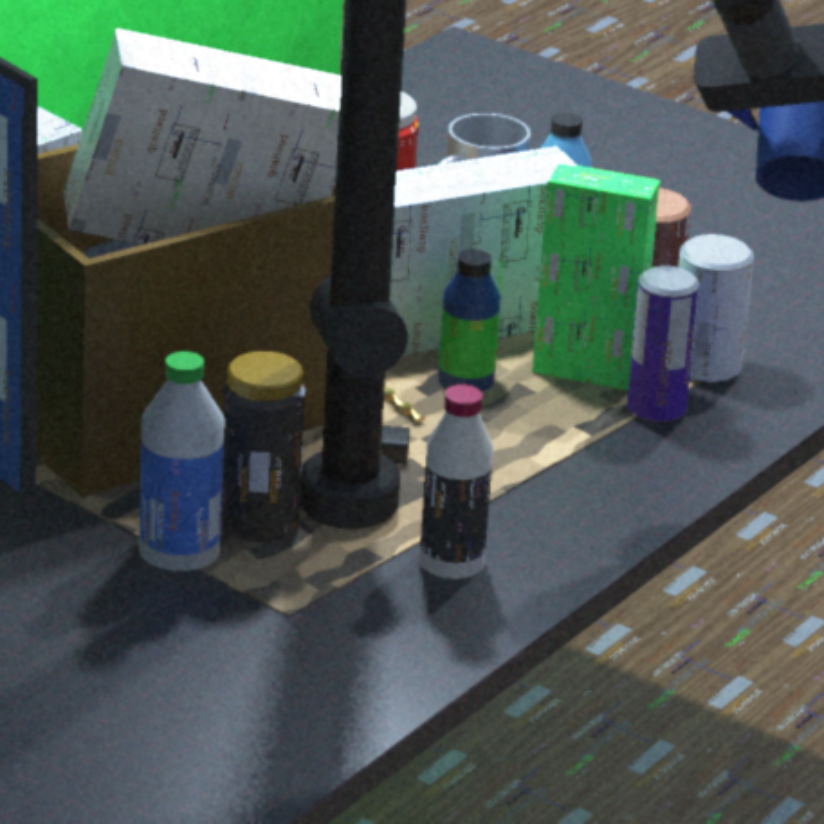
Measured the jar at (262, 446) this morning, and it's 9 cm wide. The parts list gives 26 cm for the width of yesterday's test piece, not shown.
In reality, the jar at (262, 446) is 9 cm wide.
